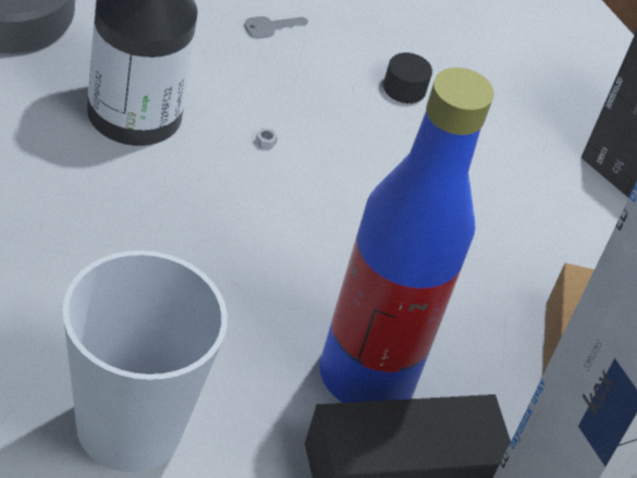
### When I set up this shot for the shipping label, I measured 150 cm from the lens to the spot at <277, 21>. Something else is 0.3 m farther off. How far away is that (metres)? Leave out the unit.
1.8

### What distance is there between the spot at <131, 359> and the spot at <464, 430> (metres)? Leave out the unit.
0.259

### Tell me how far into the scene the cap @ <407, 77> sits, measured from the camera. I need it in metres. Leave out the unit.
1.441

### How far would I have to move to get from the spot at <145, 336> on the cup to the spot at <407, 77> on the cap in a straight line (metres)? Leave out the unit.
0.434

